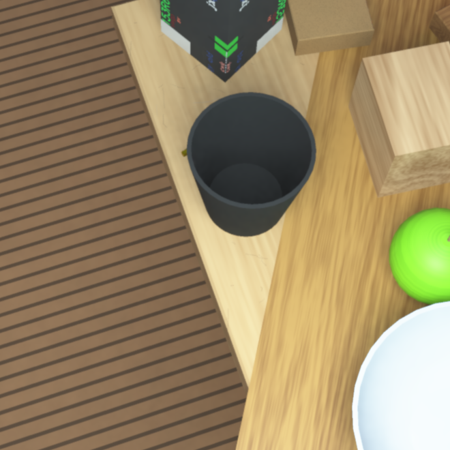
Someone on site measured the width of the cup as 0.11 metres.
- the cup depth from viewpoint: 0.99 metres
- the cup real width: 0.11 metres
